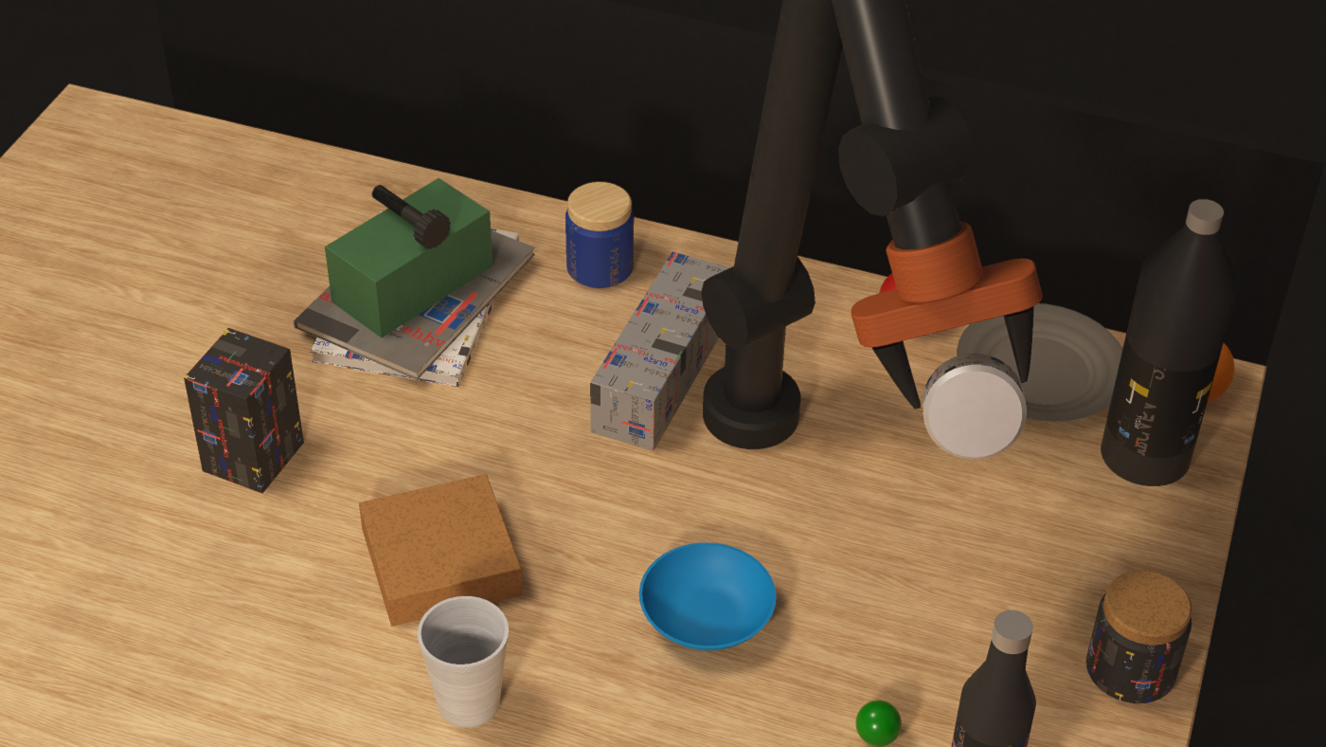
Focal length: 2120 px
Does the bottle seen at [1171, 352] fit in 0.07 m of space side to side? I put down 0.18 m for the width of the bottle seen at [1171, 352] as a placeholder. no
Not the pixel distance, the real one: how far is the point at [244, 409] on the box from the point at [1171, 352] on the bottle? approximately 0.85 m
